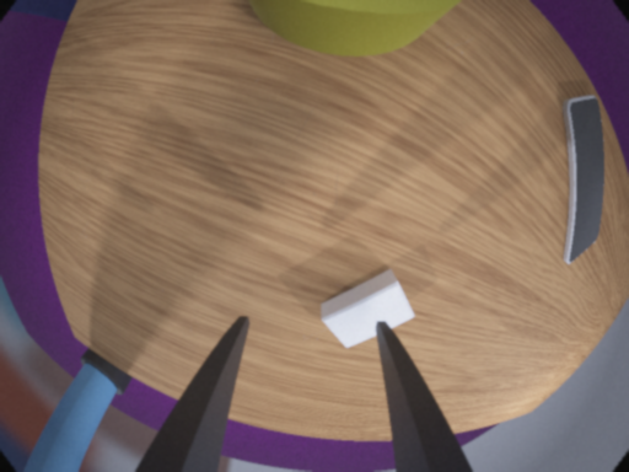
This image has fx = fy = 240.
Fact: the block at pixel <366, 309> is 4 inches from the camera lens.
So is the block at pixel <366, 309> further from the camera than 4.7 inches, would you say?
no
